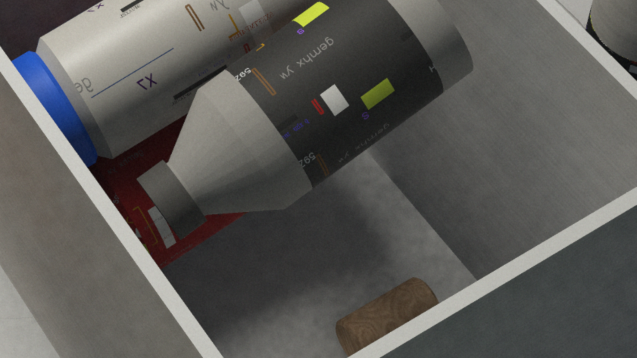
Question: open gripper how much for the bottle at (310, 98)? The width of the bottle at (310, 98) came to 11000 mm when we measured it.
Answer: Roughly 58 mm. The 11000 mm figure must have the wrong number or unit.

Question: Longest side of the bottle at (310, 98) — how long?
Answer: 135 mm

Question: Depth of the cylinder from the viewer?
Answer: 801 mm

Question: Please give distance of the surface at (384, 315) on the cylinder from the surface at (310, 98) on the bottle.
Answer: 190 mm

